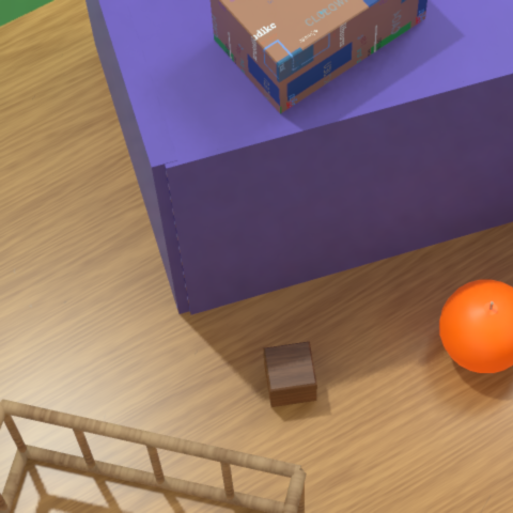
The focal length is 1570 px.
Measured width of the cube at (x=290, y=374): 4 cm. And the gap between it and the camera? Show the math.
Physical size = 4.0 cm (from the question)
Edges: (266, 378), (313, 370)
Size in the image = √((313 − 266)² + (378 − 370)²) = 48 px
Distance from the camera = focal length × physical size / size in the image = 1570 × 4.0 / 48 = 130.8 cm
